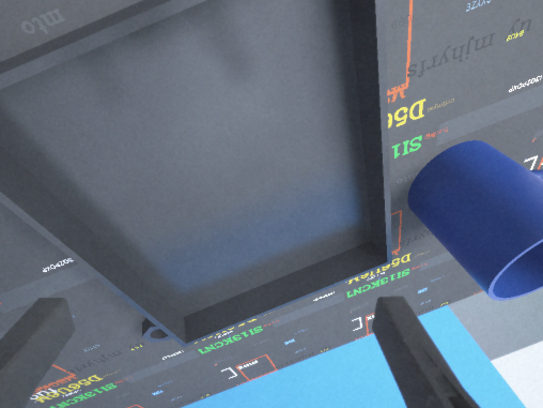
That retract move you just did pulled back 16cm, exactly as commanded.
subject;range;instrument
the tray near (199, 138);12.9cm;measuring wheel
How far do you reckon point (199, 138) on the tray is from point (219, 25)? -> I get 4.2cm.
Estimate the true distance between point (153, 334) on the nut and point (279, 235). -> Straight line: 10.6cm.
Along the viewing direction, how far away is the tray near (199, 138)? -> 12.9cm from the camera.
